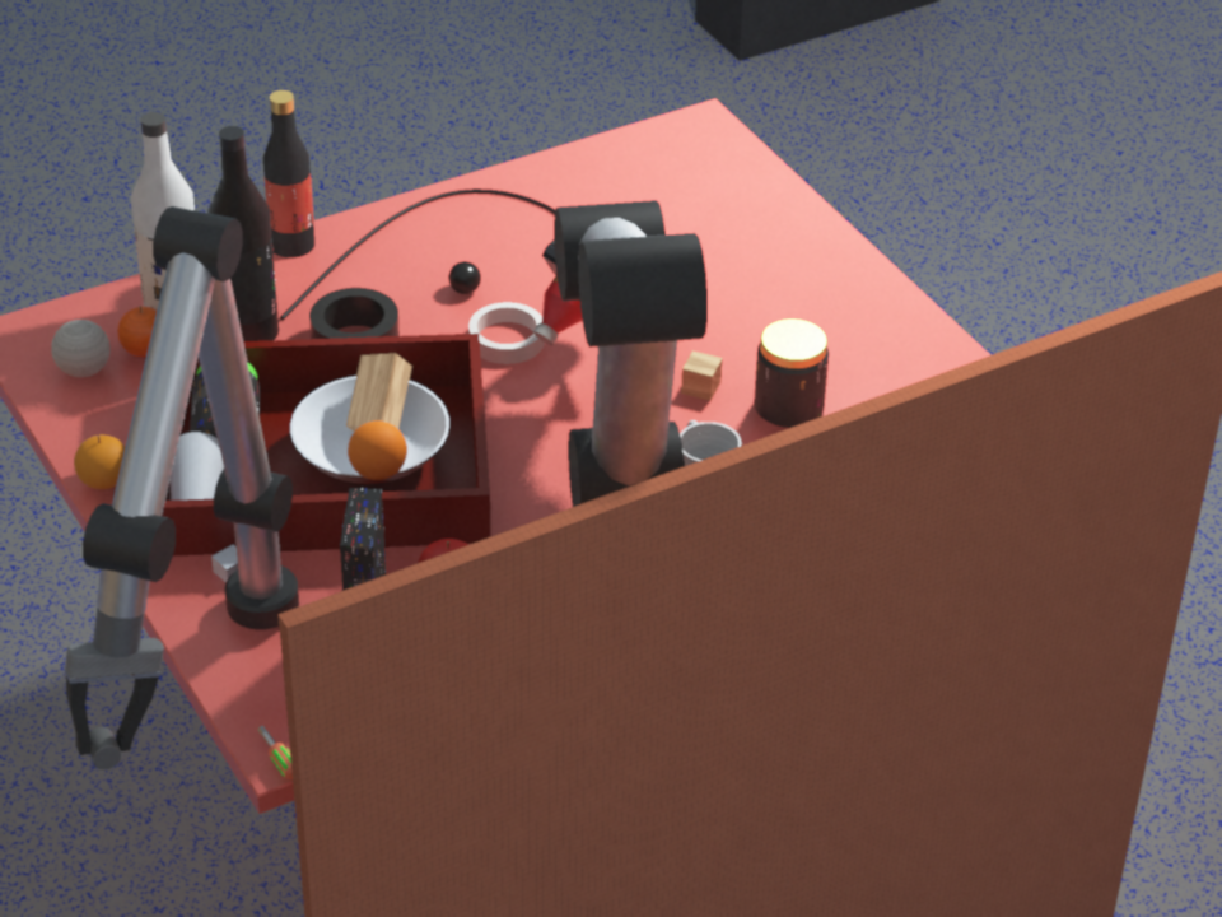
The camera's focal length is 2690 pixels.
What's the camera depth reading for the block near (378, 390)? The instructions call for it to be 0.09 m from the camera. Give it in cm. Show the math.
Physical span ≈ 6.1 cm
Endpoints: (354, 387), (403, 398)
Span in the image = sqrt((403 - 354)^2 + (398 - 387)^2) = 50 px
Depth = focal length * physical span / span in the image = 2690 * 6.1 / 50 = 328.2 cm
